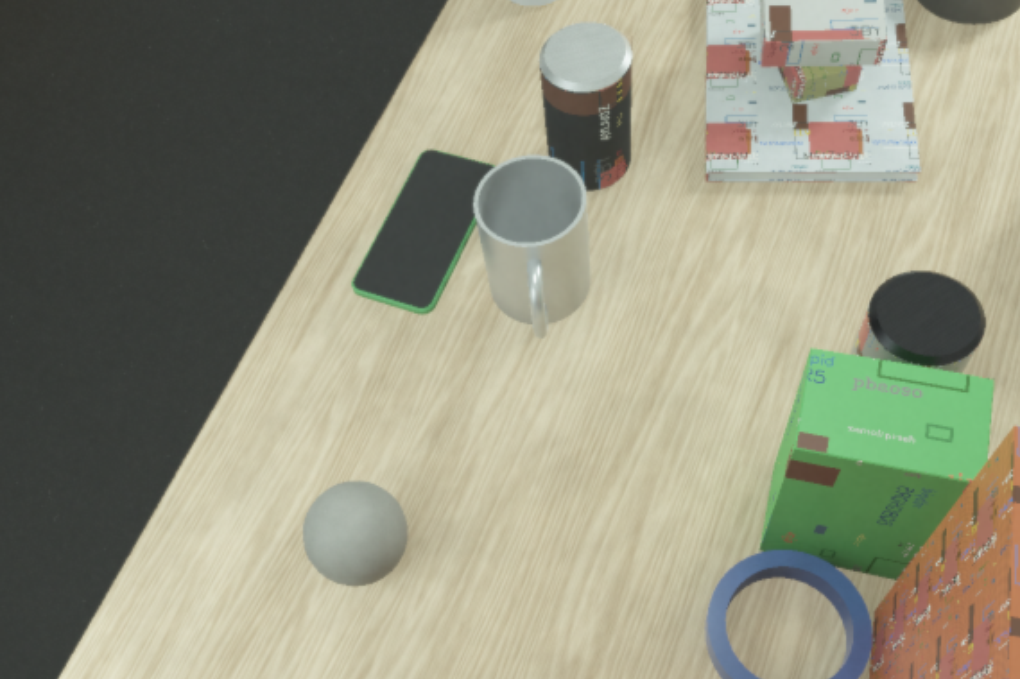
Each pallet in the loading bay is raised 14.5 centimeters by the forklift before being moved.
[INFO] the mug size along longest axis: 12.8 centimeters
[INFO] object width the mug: 7.4 centimeters
